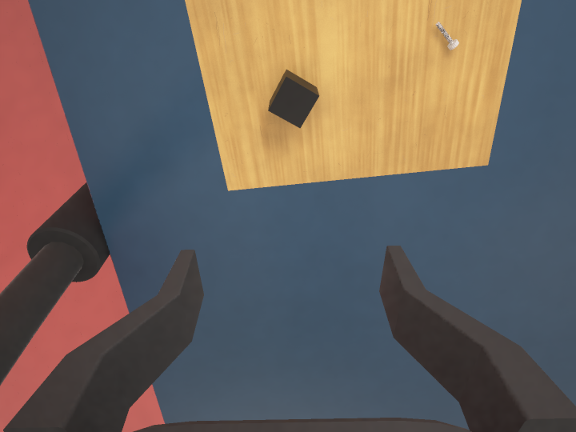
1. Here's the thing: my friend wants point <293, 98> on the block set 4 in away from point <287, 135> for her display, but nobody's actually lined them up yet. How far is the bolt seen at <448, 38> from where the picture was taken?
It's roughly 13.3 in from the lens.
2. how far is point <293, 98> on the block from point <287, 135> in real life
Estimated: 2.4 in.
